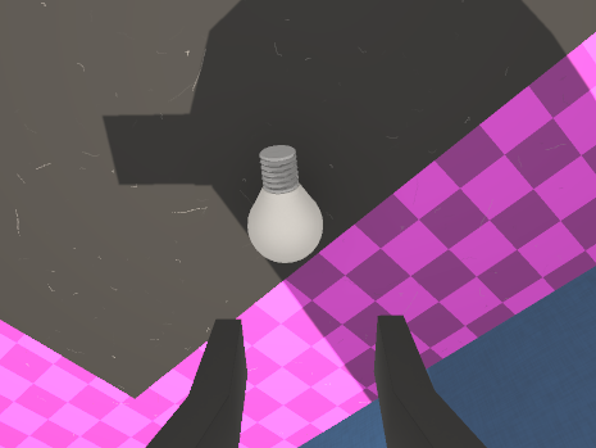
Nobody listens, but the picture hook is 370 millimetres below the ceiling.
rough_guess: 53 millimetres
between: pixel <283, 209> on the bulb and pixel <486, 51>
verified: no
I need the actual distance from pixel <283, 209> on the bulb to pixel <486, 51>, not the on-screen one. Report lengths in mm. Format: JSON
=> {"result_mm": 93}
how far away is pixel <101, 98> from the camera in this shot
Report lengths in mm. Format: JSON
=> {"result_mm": 183}
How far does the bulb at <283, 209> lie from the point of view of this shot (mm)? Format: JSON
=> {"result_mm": 178}
